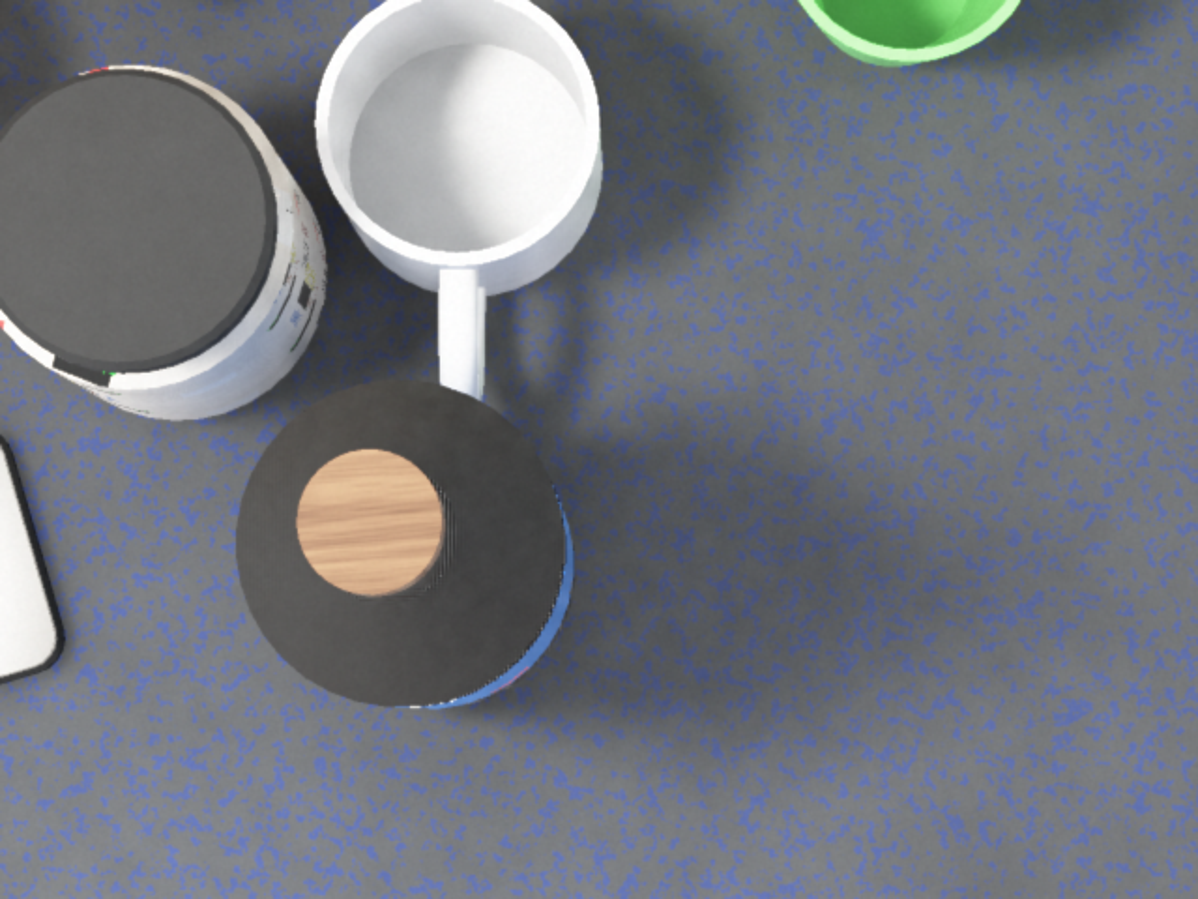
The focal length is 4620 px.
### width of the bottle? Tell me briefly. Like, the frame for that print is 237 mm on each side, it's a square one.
It's about 81 mm across.

